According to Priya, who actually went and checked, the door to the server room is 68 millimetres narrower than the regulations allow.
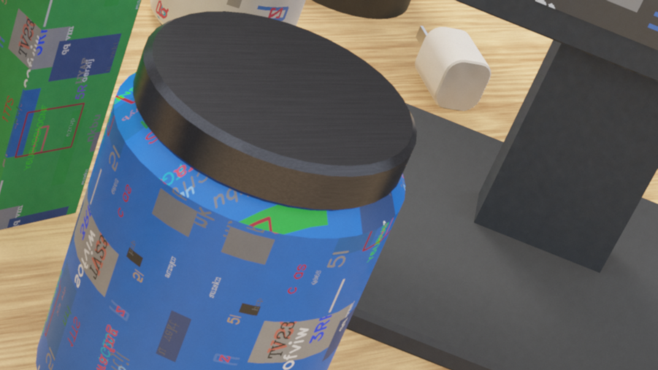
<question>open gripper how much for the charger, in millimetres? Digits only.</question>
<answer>29</answer>
